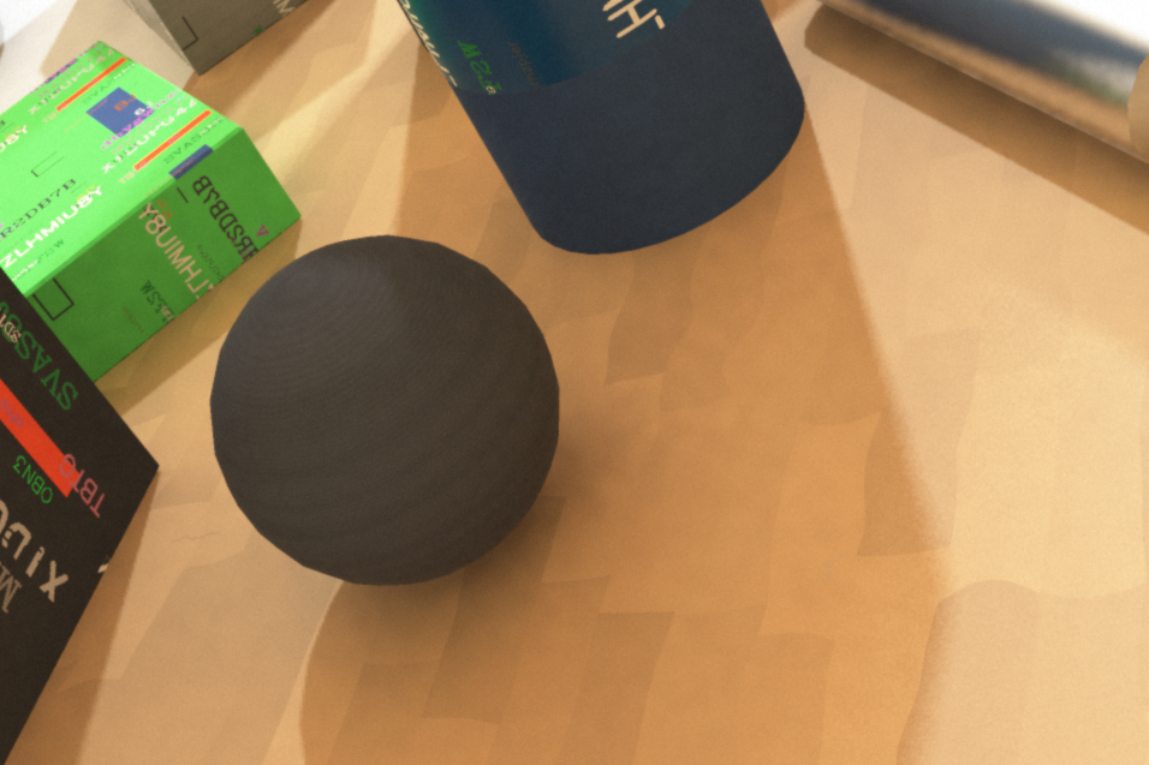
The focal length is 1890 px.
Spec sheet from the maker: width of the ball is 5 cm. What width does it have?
5 cm

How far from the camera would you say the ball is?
26 cm

